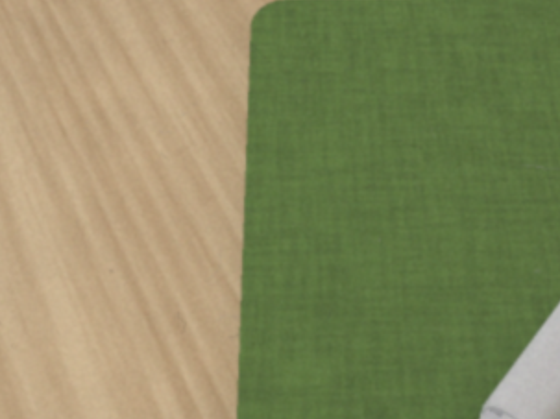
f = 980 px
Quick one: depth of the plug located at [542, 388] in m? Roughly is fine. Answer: I'd estimate 0.19 m.
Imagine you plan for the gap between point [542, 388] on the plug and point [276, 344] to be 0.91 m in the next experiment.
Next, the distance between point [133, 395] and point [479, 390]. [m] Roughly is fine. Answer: Approximately 0.07 m.
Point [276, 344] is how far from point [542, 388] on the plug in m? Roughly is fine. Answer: It's about 0.06 m.
